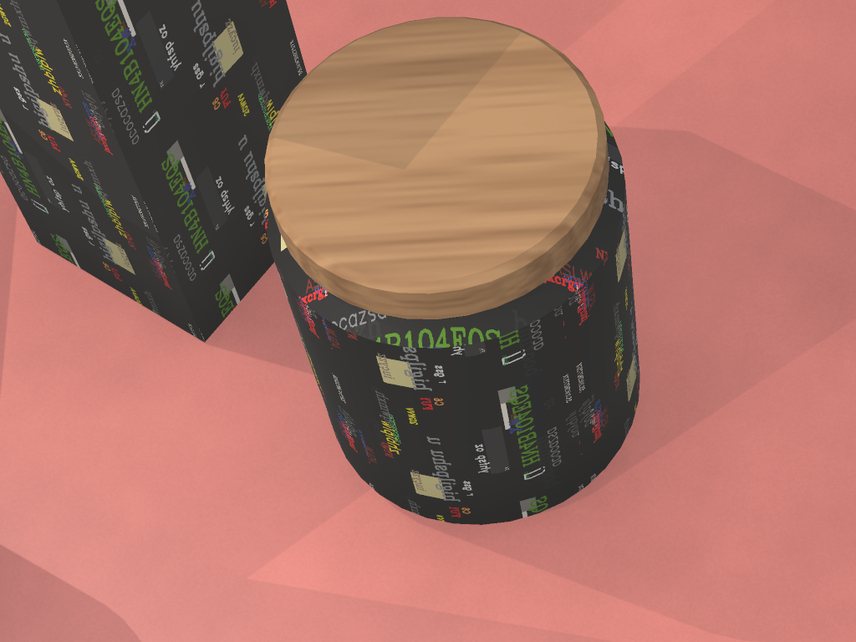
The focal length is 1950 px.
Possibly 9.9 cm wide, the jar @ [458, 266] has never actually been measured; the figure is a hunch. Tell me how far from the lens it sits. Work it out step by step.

Real size ≈ 8.6 cm
Edge pixels: (282, 284), (630, 258)
Apparent size = √((630 - 282)² + (284 - 258)²) = 349 px
Depth = focal length · real size / apparent size = 1950 · 8.6 / 349 = 48.1 cm
